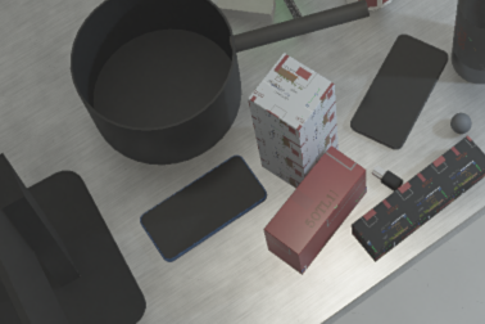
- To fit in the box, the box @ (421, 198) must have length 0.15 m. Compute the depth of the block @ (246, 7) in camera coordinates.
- around 1.63 m
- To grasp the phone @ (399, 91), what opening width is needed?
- around 0.07 m
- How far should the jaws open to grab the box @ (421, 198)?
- around 0.05 m
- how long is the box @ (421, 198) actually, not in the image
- around 0.19 m
